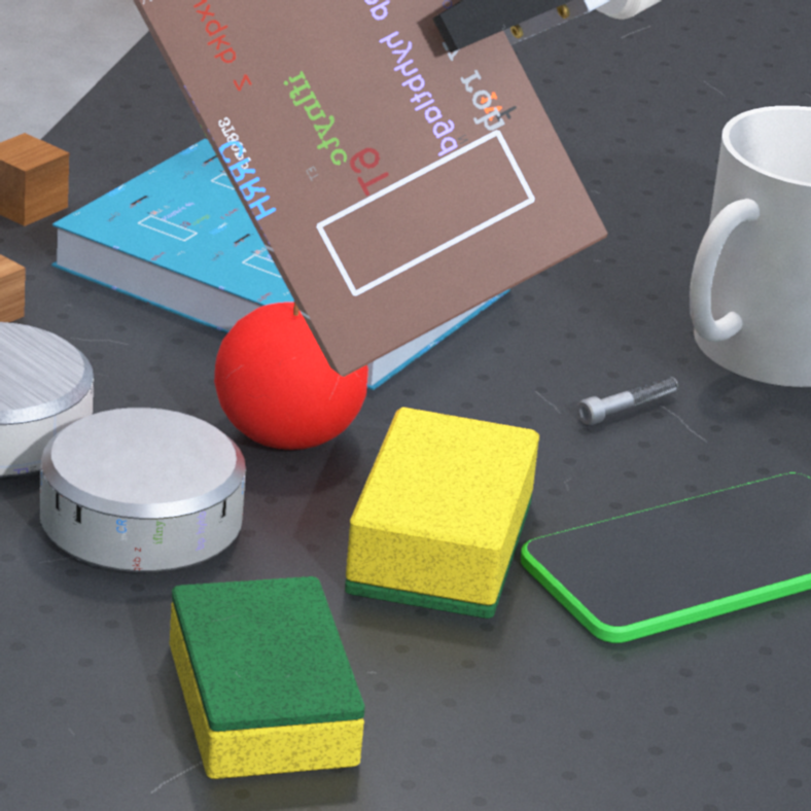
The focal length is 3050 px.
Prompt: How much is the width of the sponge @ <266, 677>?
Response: around 66 mm

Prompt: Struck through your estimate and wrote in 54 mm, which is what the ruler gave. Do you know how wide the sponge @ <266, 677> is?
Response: 54 mm

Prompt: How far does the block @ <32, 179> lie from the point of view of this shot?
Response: around 1245 mm

